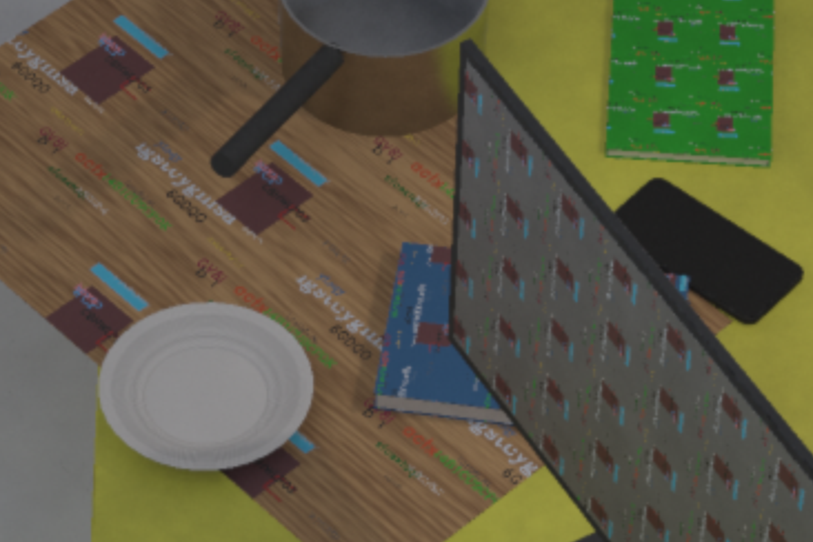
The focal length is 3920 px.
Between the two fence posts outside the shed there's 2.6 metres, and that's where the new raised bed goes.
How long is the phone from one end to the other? 0.15 metres
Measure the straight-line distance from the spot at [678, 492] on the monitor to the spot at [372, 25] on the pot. 0.74 metres
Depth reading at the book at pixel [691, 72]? 3.16 metres
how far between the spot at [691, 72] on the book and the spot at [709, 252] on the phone 0.19 metres
